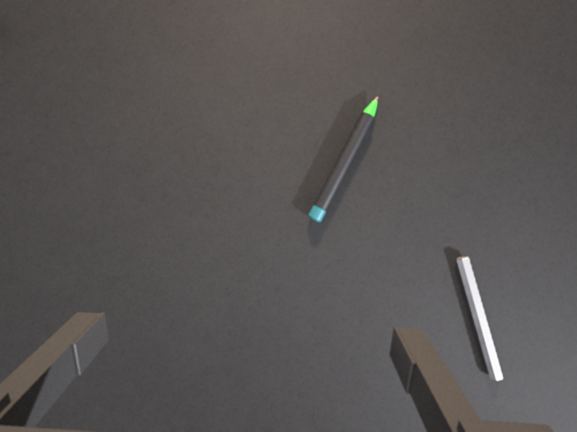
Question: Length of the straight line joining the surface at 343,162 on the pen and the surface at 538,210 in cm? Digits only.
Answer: 13.6

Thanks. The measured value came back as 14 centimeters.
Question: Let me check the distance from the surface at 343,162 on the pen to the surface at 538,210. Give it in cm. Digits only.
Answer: 14

